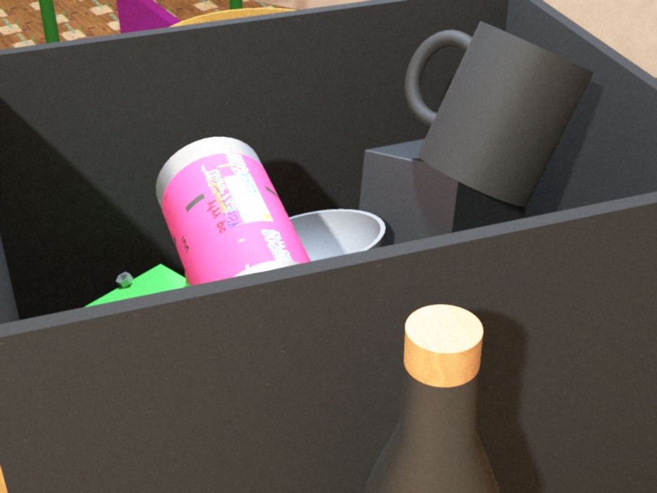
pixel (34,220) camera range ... 71 cm.
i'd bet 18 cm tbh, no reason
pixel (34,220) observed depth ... 71 cm.
